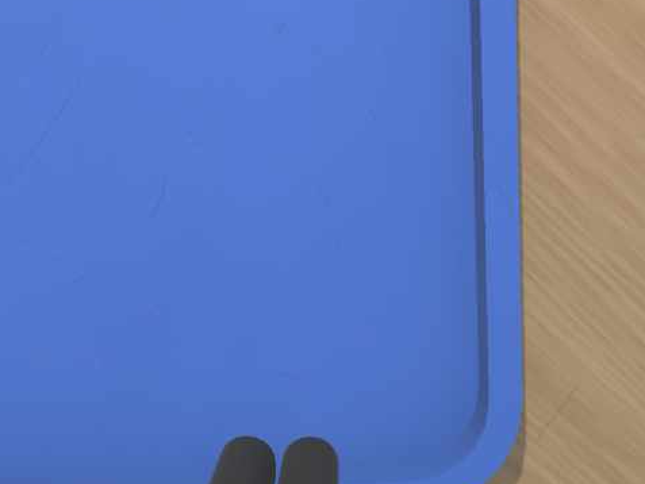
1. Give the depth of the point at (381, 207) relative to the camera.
about 166 millimetres
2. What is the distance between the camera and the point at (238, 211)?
about 166 millimetres
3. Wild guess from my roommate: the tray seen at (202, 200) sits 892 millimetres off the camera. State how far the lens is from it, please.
about 165 millimetres
